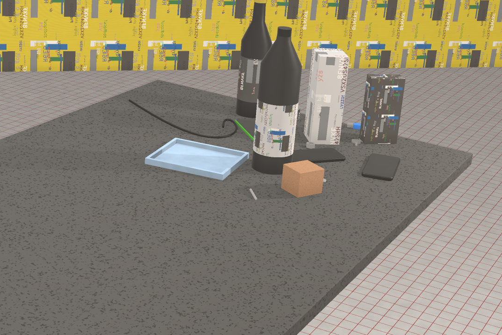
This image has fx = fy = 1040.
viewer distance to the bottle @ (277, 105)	7.2 ft
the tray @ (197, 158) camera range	7.5 ft
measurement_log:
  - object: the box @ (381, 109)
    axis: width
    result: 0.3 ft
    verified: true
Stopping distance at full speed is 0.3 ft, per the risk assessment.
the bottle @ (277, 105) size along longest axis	1 ft
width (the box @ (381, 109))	0.3 ft
